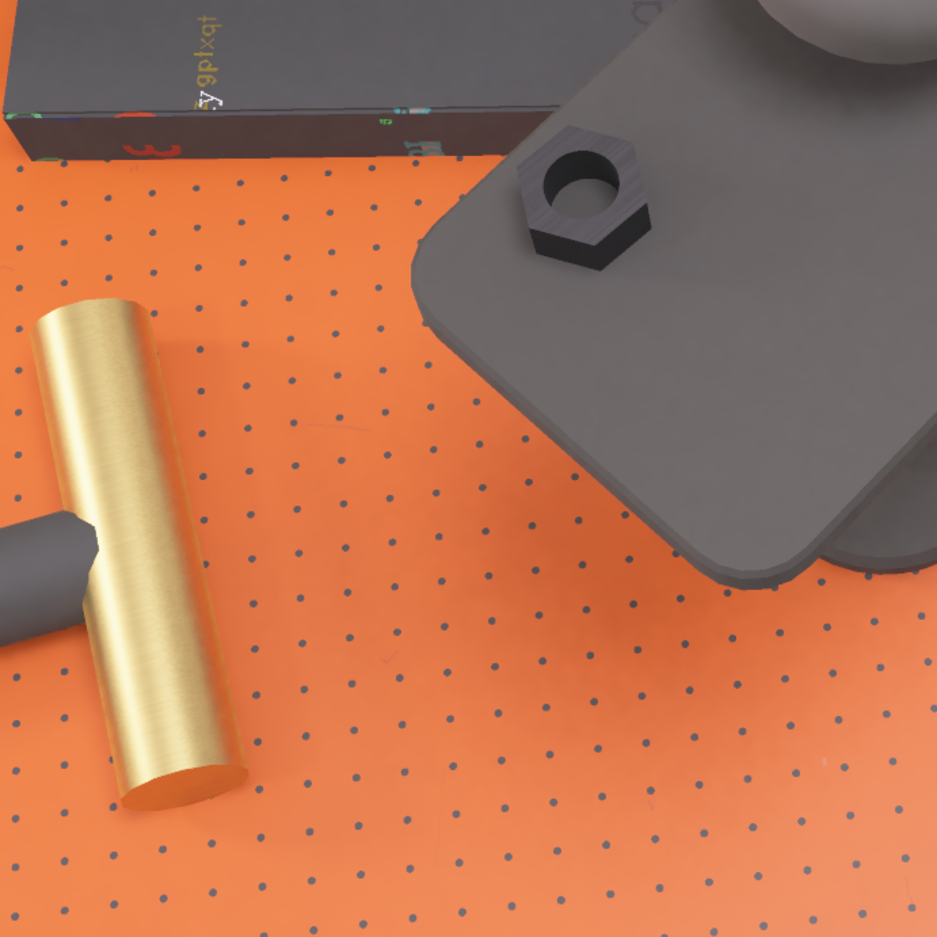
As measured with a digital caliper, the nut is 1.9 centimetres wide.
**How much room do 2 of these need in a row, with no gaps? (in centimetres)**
It works out to 3.8 centimetres.

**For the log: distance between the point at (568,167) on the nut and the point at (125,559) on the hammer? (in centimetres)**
The straight-line distance between the point at (568,167) on the nut and the point at (125,559) on the hammer is 18 centimetres.

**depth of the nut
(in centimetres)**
The depth at the nut is 41.2 centimetres.

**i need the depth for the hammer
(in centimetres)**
Measured from the camera, the hammer is 53.7 centimetres away.

